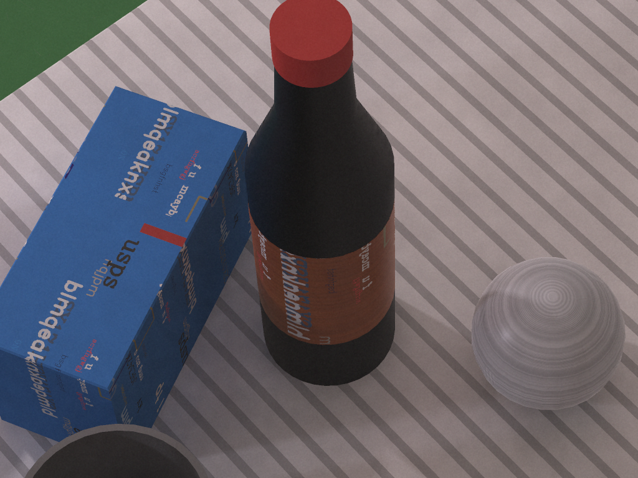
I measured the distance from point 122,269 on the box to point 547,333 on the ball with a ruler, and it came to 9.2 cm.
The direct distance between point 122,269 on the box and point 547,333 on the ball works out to 9.2 cm.
